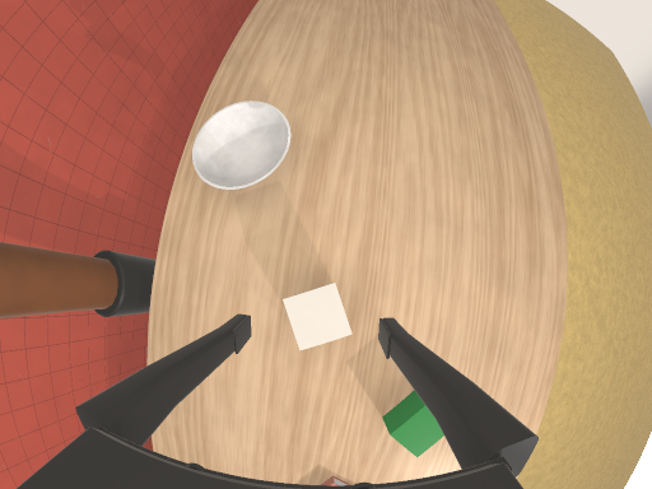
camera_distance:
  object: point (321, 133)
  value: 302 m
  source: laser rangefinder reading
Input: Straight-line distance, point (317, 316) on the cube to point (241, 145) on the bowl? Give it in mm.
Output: 222 millimetres.
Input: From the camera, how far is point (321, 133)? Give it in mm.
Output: It looks closer to 302 millimetres, so I'd double-check that 302 m.
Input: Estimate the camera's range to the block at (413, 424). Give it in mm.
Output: 211 millimetres.
